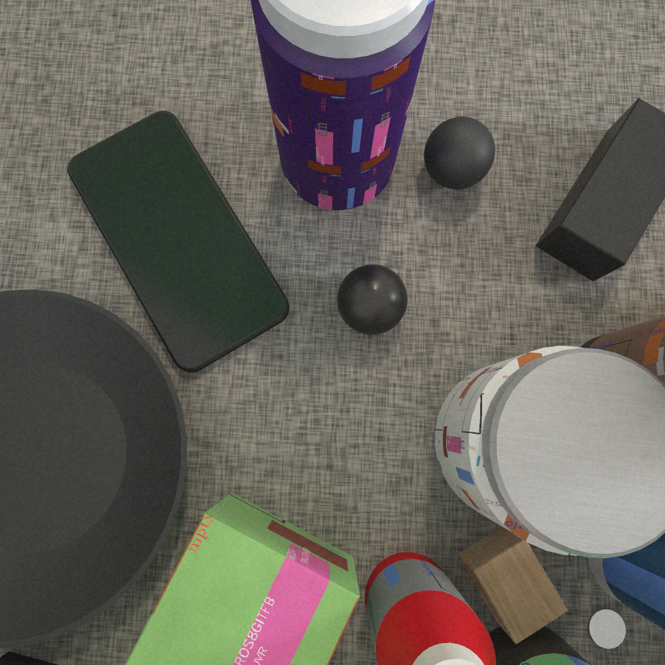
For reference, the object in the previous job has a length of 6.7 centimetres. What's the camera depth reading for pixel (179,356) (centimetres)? 29.8 cm
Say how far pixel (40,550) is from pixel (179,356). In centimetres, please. 12.5 cm
